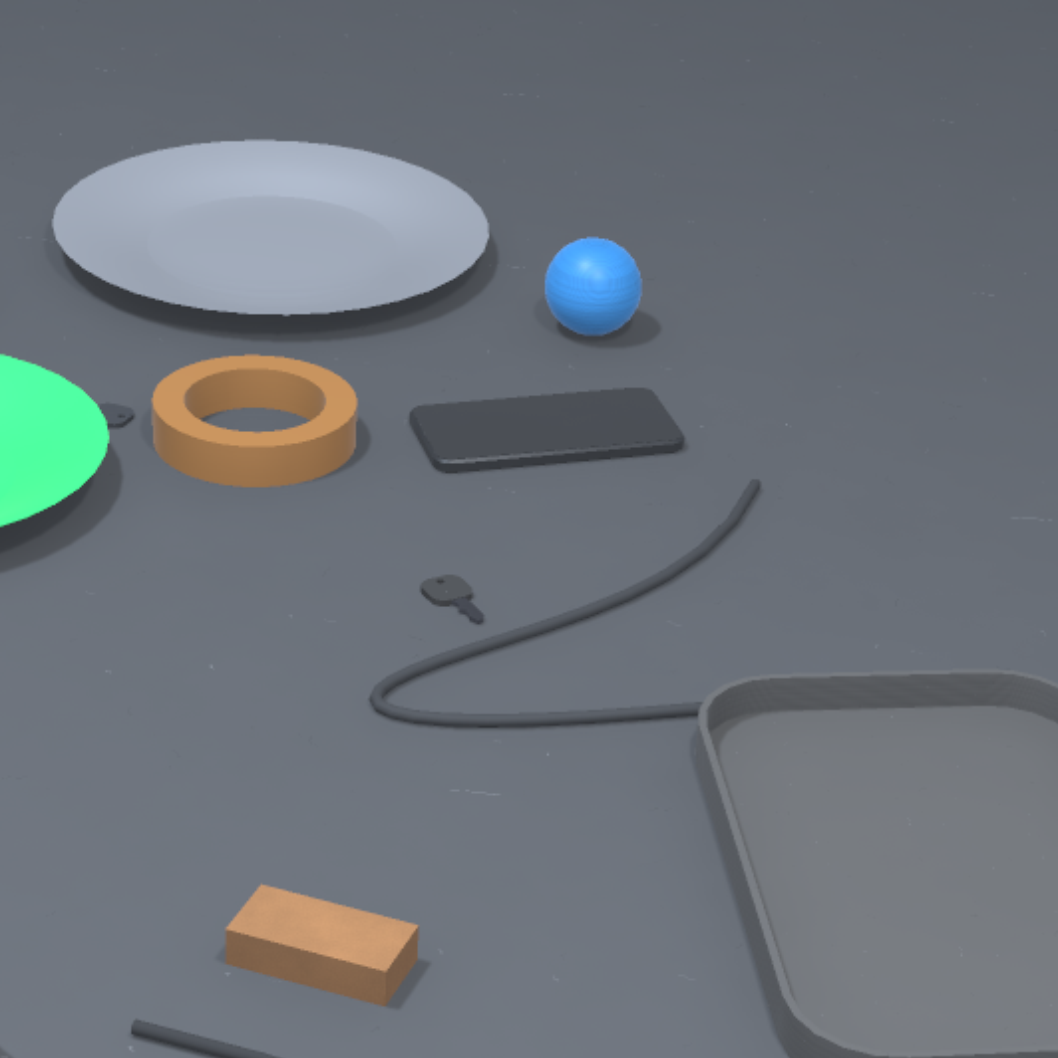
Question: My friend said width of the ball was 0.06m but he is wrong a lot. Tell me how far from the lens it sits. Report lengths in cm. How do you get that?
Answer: Actual size ≈ 5.5 cm
Edges: (545, 287), (641, 287)
Apparent size = 641 − 545 = 96 px
Focal length ≈ 3090 px
Distance = focal length × actual size / apparent size = 3090 × 5.5 / 96 = 177.0 cm
